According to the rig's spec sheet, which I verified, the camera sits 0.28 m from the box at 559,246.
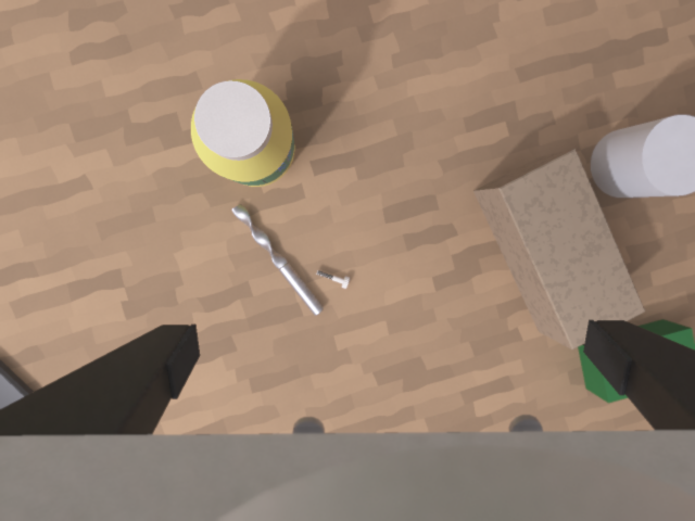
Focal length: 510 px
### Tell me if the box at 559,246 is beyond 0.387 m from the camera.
nope

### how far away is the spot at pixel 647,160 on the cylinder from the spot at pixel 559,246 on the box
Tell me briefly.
It comes to 0.064 m.

